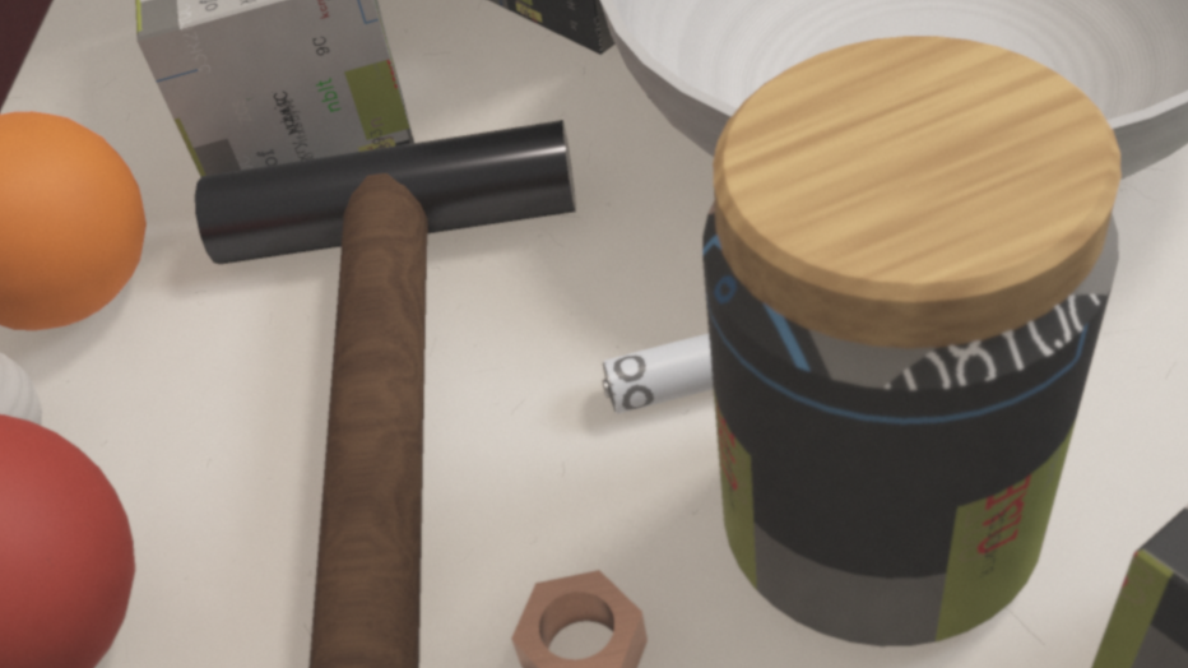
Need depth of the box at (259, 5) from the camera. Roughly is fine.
Roughly 14 inches from the viewpoint.
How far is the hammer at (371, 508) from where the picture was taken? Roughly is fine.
Around 12 inches.
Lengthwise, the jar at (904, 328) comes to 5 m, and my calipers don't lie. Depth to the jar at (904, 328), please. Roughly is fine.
8 inches, roughly.
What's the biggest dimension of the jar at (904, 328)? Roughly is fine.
That 5 m doesn't fit this picture. I'd estimate 5 inches.
